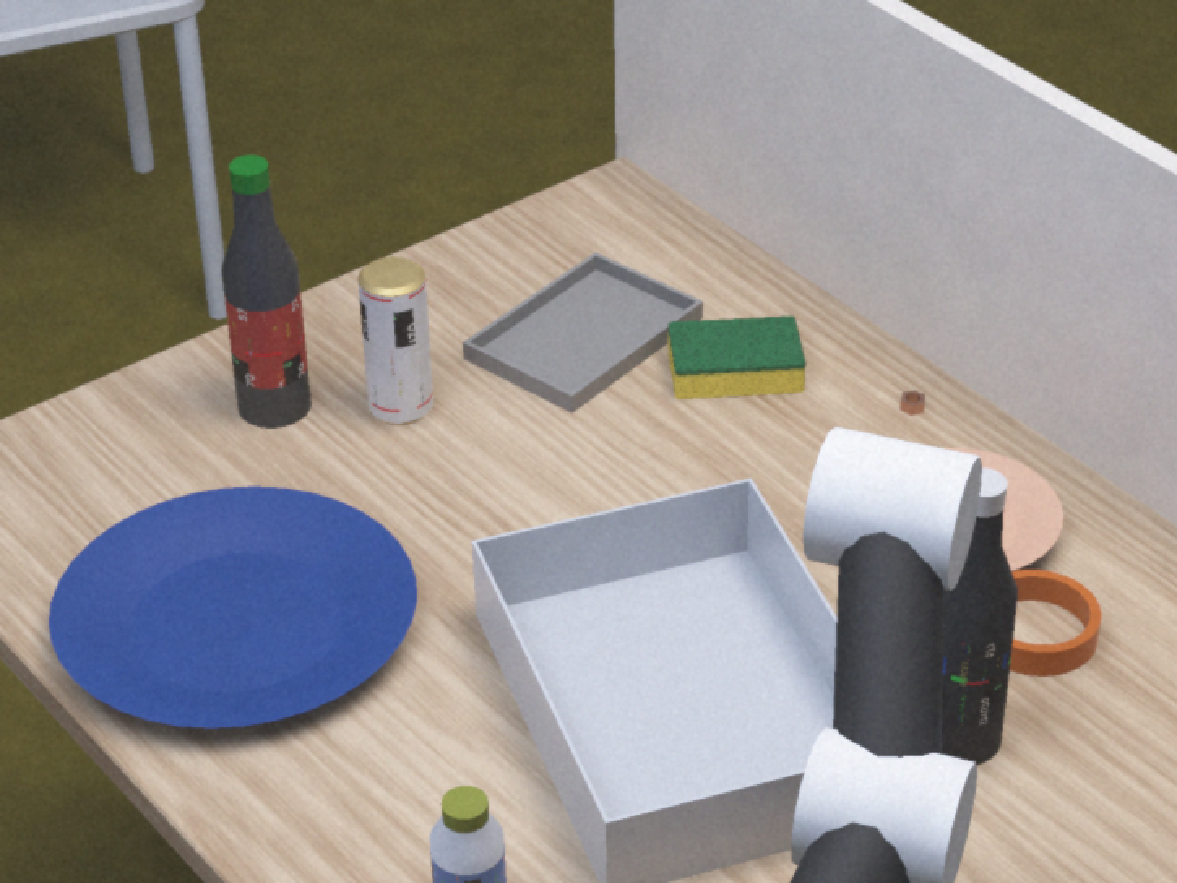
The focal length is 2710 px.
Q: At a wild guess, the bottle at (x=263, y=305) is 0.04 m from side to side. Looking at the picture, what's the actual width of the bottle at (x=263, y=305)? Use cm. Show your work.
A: Distance from the camera ≈ 213.4 cm
Endpoints: (225, 295), (299, 288)
Size in the image = √((299 - 225)² + (295 - 288)²) = 74 px
True size = distance from the camera × size in the image / focal length = 213.4 × 74 / 2710 = 5.8 cm
